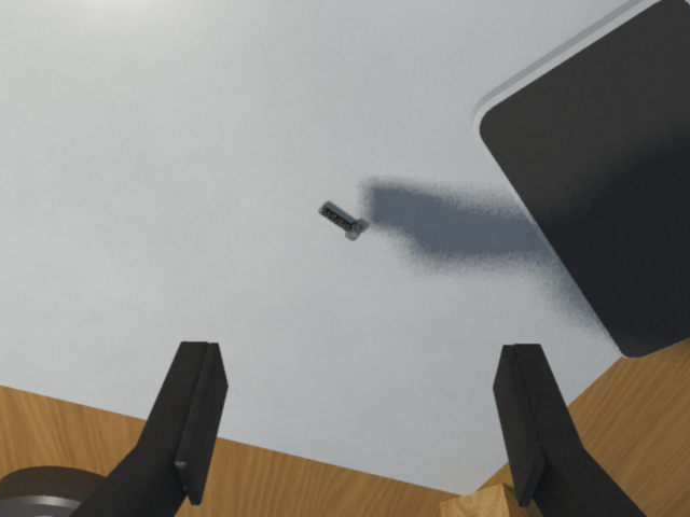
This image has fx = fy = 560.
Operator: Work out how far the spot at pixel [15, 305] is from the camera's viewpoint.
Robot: Roughly 25 cm from the viewpoint.
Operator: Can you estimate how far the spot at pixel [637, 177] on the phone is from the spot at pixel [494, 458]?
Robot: 19.2 cm
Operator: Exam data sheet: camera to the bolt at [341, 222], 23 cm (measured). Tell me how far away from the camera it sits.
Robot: The answer is 23 cm.
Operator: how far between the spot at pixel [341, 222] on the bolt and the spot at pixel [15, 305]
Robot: 16.3 cm
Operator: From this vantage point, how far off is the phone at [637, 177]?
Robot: 21.1 cm.
